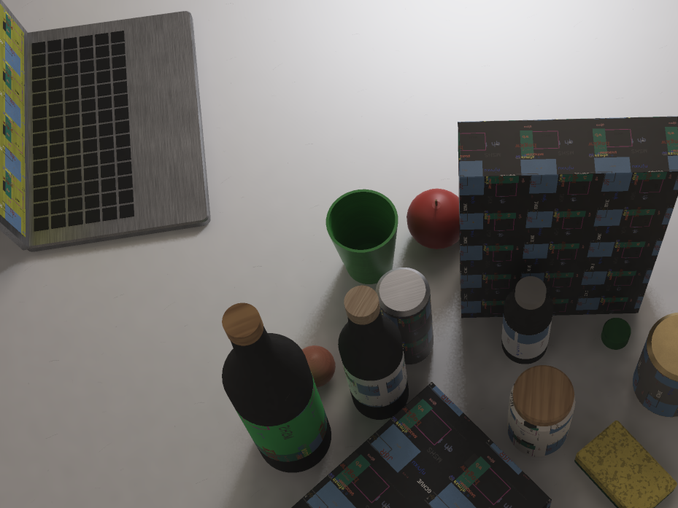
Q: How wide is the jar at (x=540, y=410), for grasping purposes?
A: 6.2 centimeters.
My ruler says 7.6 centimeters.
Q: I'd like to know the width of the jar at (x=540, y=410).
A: 7.6 centimeters.
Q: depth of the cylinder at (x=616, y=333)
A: 143.4 centimeters.
